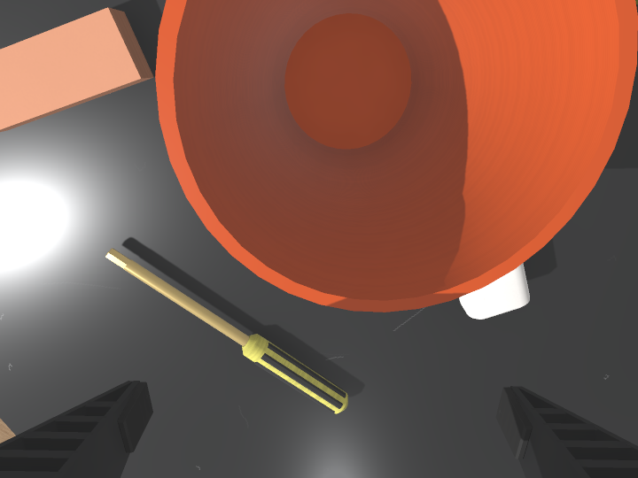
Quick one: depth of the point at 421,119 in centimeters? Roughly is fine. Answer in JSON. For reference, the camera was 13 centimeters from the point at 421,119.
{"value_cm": 13}

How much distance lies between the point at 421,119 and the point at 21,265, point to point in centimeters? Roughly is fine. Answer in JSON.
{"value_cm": 17}

